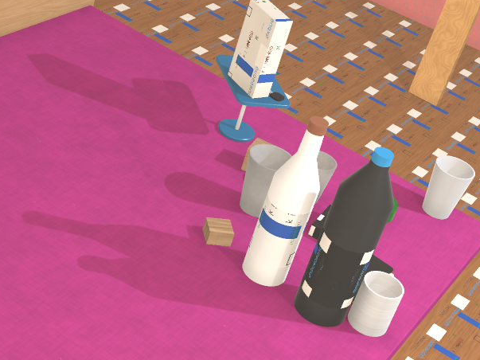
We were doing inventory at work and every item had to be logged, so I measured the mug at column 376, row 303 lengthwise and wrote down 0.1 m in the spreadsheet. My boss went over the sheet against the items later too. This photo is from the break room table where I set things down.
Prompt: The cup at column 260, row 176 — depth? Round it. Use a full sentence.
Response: The cup at column 260, row 176 sits 1.7 m from the camera.

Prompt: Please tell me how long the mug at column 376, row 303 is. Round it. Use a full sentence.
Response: The span of the mug at column 376, row 303 along its longest direction is 0.1 m.

